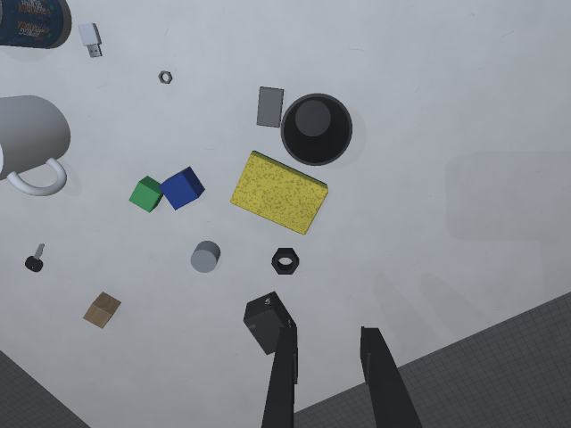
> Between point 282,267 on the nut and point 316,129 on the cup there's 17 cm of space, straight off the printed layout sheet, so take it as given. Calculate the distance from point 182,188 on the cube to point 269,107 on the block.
Straight line: 12.6 cm.
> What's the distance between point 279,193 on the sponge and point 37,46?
Straight line: 27.1 cm.
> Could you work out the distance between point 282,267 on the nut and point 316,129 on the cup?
Using the given value, 17 cm.
